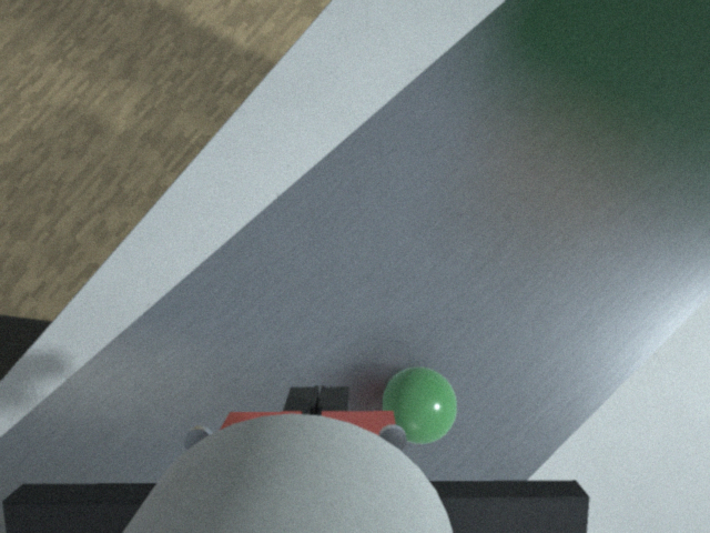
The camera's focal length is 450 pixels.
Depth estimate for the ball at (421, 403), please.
22.4 cm
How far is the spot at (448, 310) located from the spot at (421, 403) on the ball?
6.8 cm
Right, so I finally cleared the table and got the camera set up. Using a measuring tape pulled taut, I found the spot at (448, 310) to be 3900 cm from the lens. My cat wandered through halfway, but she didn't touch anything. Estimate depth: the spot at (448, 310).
That 3900 cm doesn't fit this picture. I'd estimate 27.2 cm.
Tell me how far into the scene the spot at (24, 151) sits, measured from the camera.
123.1 cm
